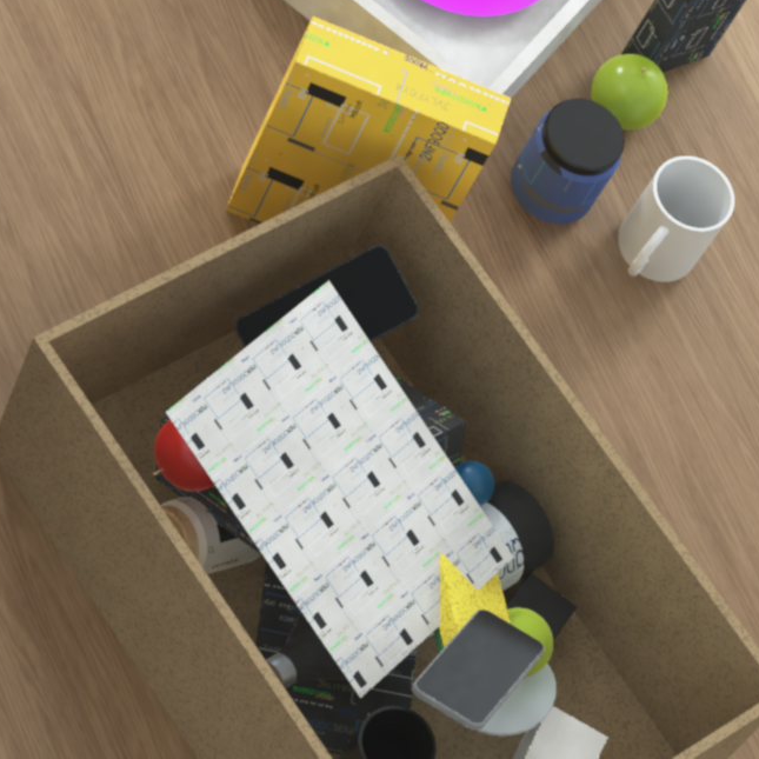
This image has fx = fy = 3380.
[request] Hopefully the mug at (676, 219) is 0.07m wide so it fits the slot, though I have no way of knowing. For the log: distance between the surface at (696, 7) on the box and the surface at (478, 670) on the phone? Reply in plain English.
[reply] Straight-line distance, the surface at (696, 7) on the box to the surface at (478, 670) on the phone: 0.8m.
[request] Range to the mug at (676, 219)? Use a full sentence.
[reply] The camera sees the mug at (676, 219) at a depth of 3.38m.
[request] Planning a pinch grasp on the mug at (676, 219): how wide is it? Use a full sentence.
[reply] The true width of the mug at (676, 219) is 0.08m.
